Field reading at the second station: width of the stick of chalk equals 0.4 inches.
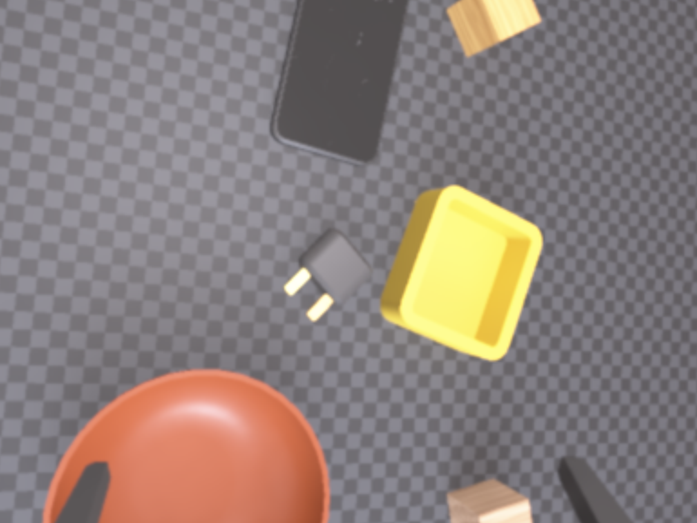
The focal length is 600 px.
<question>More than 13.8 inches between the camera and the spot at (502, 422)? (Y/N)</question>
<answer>Y</answer>
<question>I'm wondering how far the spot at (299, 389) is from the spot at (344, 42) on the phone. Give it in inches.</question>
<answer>approximately 8.8 inches</answer>
